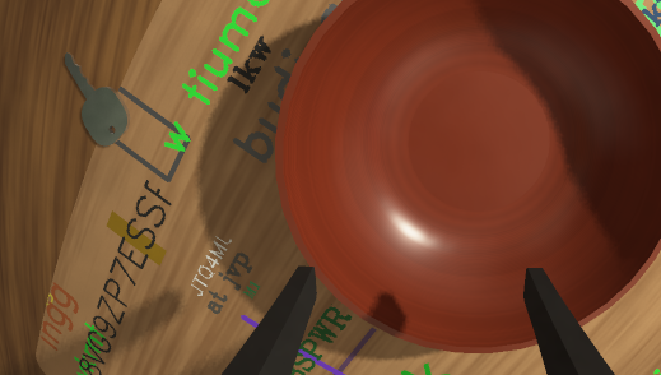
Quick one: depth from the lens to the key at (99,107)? 0.231 meters
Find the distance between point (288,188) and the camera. 0.179 meters
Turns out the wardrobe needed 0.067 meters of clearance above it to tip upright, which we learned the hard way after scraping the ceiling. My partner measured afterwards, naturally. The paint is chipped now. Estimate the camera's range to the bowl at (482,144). 0.202 meters
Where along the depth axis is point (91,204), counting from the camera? 0.252 meters
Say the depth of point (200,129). 0.227 meters
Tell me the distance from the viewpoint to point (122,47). 0.223 meters
